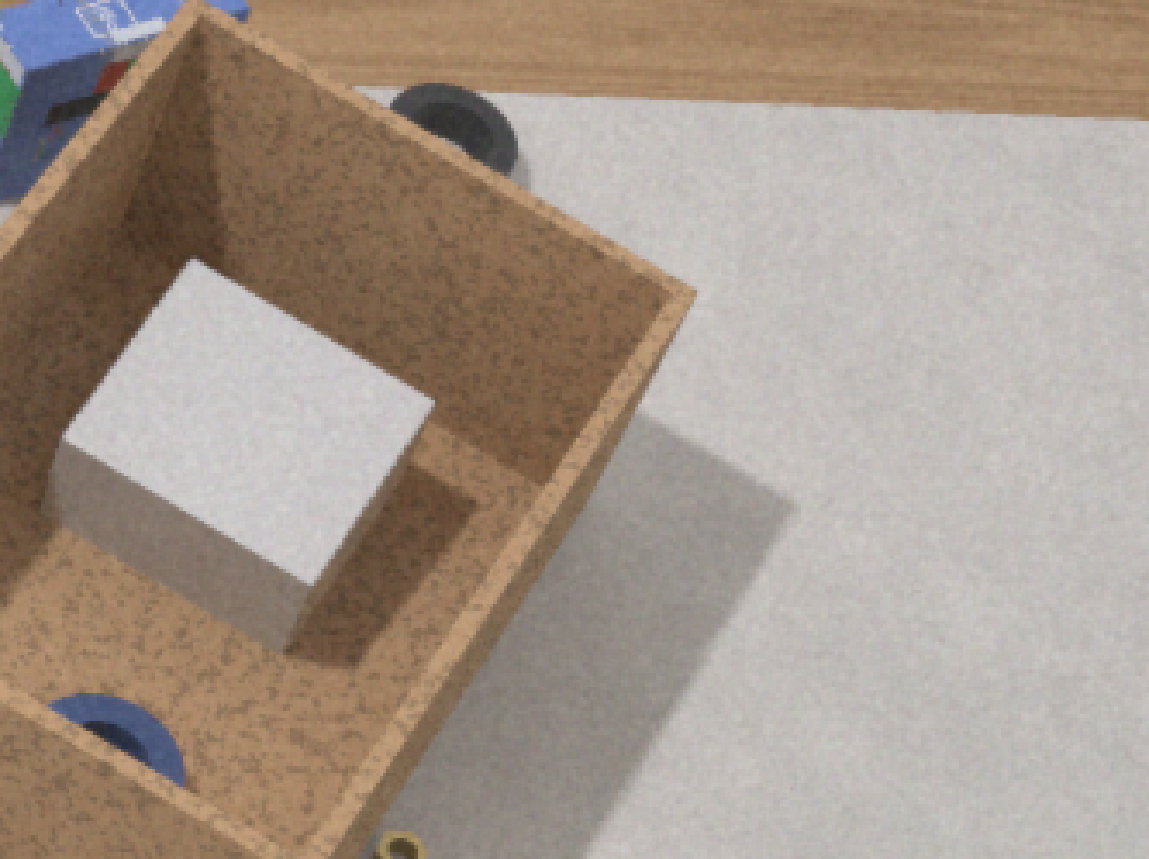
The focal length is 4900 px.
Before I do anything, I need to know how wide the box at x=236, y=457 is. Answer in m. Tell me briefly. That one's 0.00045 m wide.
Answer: About 0.1 m, going by the photo. Is 0.00045 m a typo?
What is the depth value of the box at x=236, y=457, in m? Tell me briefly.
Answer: Close to 1.64 m.
